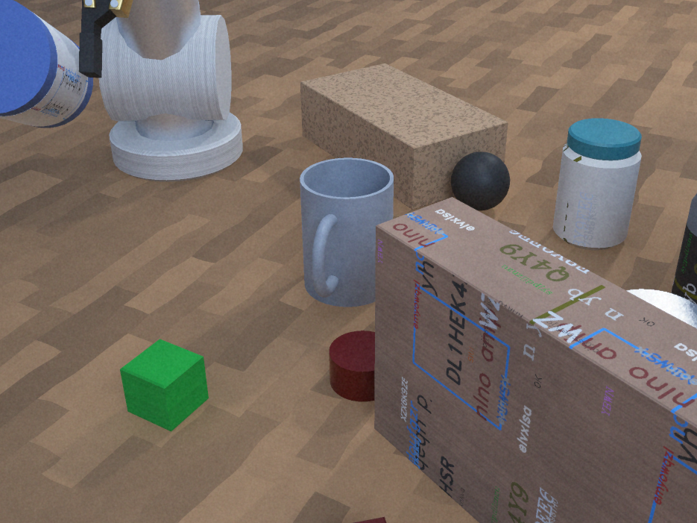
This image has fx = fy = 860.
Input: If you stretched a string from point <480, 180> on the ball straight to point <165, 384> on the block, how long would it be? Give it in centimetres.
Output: 37.8 cm
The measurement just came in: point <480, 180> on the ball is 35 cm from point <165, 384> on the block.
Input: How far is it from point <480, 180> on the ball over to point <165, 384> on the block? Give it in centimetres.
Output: 35 cm
